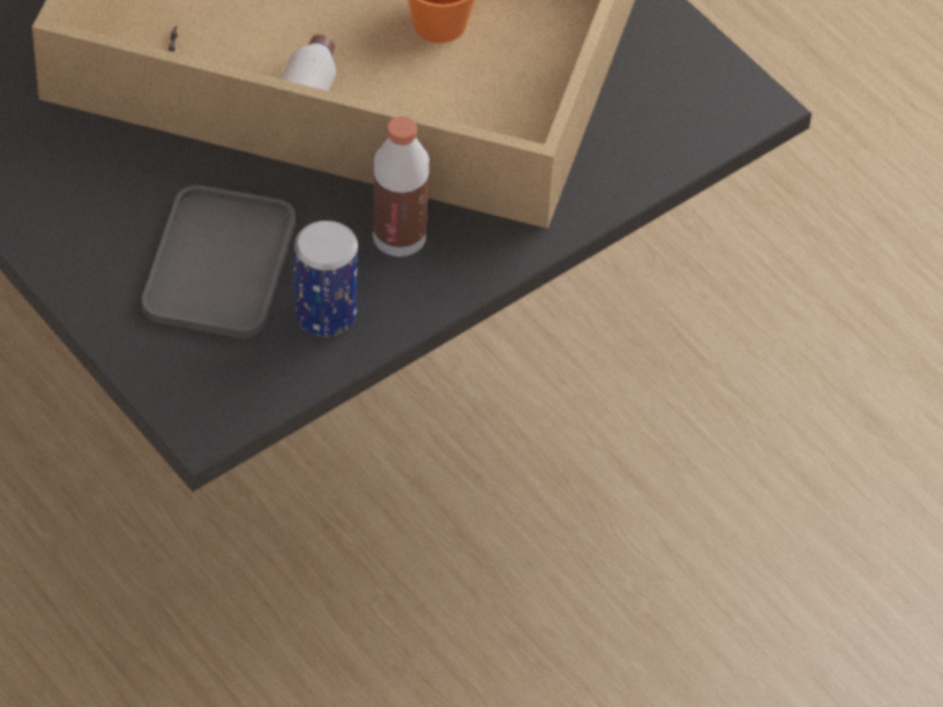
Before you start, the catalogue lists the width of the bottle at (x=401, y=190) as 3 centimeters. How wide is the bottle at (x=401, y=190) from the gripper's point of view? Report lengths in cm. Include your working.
Physical span ≈ 3.0 cm, as given
So the width is 3.0 cm.
